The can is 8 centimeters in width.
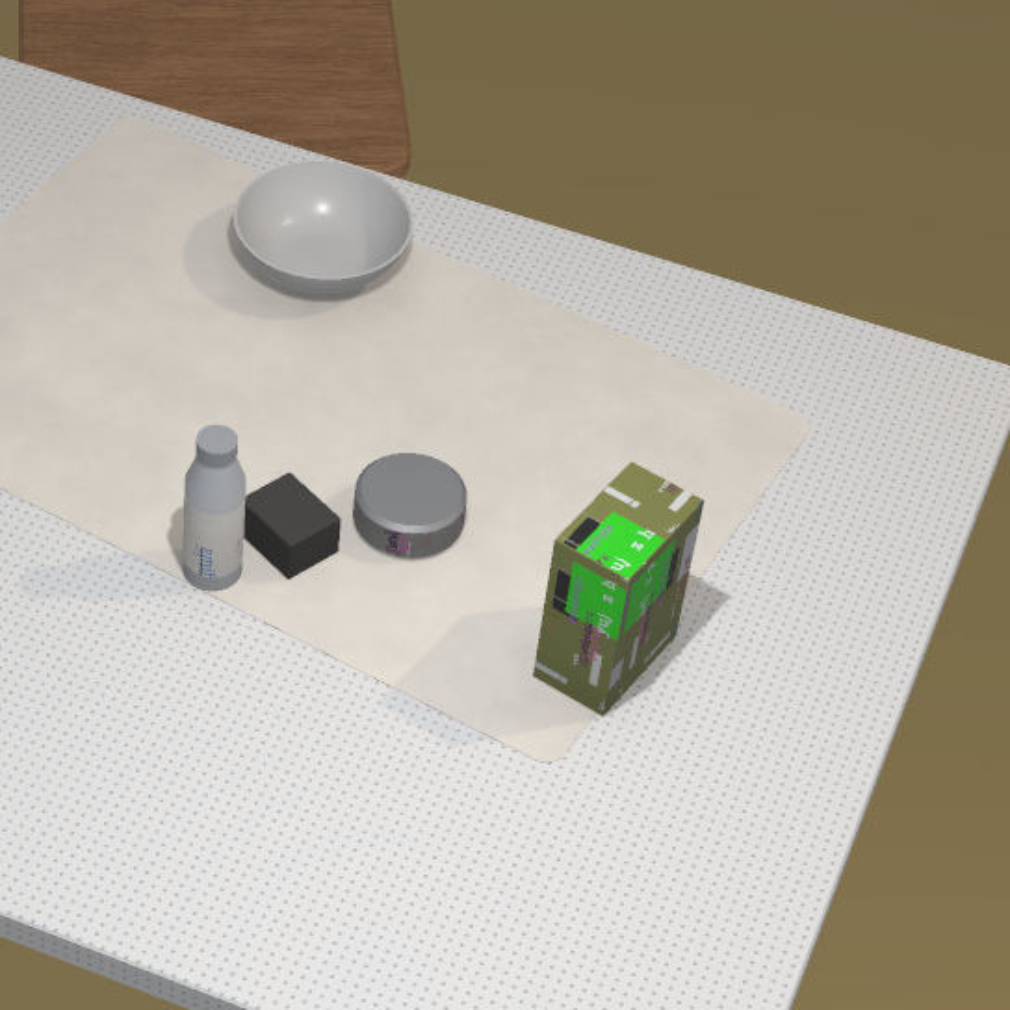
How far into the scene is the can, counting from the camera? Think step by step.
Real size = 8.0 cm, as given
Edge pixels: (355, 498), (464, 512)
Apparent size = sqrt((464 - 355)^2 + (512 - 498)^2) = 110 px
Focal length ≈ 3010 px
Distance = focal length * real size / apparent size = 3010 * 8.0 / 110 = 218.9 cm
